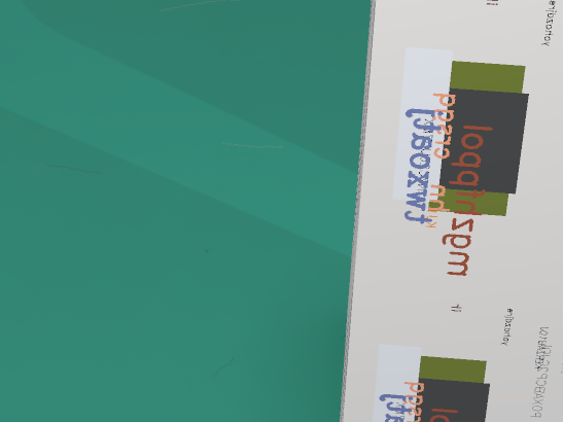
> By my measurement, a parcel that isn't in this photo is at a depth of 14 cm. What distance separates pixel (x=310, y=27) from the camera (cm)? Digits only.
88
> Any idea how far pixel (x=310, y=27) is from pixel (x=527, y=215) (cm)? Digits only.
43.9
